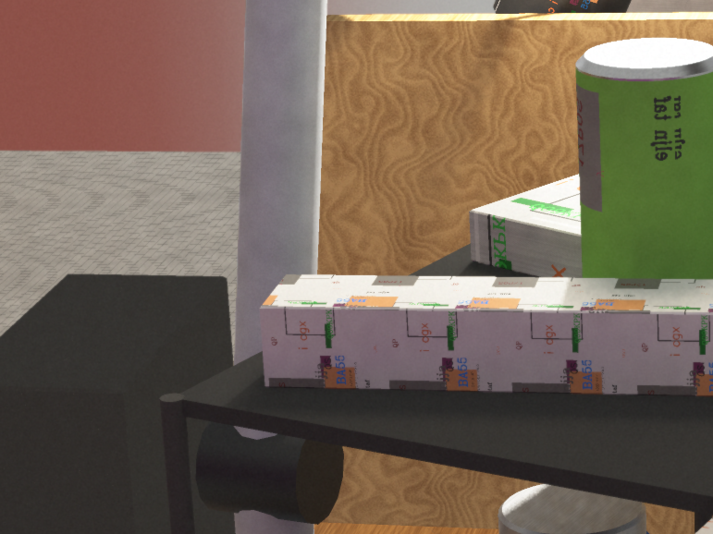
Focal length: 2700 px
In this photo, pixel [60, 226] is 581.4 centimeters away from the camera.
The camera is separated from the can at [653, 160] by 122 centimeters.
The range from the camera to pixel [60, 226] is 581.4 centimeters.
